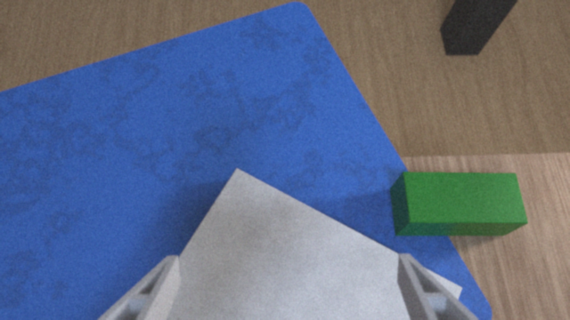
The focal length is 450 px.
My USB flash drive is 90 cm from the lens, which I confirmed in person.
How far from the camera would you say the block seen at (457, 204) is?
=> 36.2 cm
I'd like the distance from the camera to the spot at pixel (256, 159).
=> 41.2 cm
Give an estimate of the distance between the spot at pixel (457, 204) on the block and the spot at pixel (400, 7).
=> 154.6 cm
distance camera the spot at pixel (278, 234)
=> 35.9 cm
